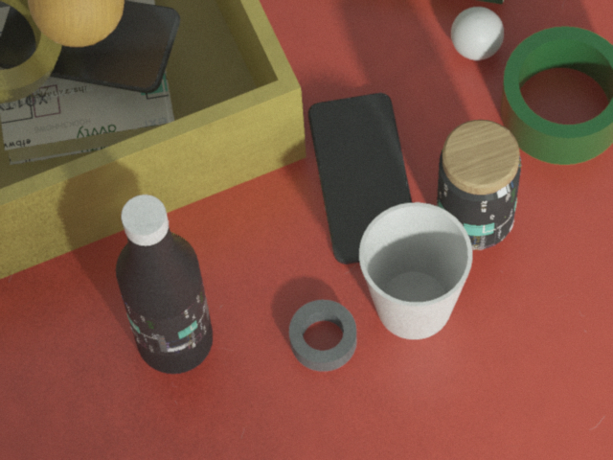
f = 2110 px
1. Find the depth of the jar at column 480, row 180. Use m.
1.56 metres.
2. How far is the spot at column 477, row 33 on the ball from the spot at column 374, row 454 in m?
0.35 metres.
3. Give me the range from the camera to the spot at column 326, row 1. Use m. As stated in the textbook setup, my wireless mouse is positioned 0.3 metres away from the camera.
1.76 metres.
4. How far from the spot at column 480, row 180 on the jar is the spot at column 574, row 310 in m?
0.15 metres.
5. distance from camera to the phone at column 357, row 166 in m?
1.68 metres.
